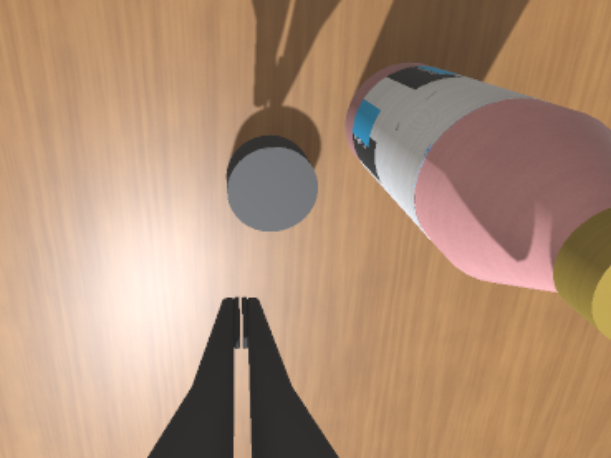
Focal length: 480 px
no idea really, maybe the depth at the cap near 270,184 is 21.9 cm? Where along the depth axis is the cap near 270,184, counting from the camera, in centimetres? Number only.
23.6
